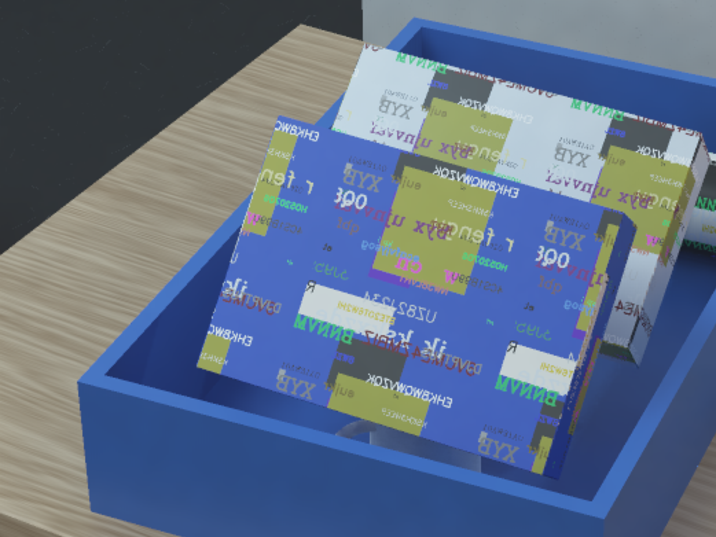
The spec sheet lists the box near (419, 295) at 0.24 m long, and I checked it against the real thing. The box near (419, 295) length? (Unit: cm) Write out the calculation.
Real size = 24.0 cm, as given
So the length is 24.0 cm.
